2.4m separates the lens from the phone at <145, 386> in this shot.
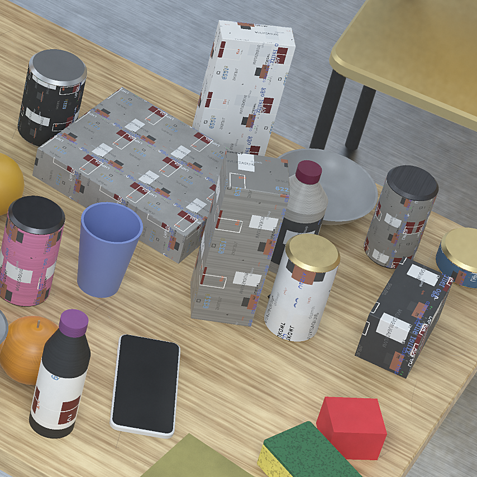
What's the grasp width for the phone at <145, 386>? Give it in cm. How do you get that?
Distance from the camera ≈ 240.0 cm (your figure)
Edge pixels: (114, 383), (177, 389)
Apparent size = √((177 − 114)² + (389 − 383)²) = 63 px
Focal length ≈ 2090 px
Real size = distance from the camera × apparent size ÷ focal length = 240.0 × 63 ÷ 2090 = 7.2 cm
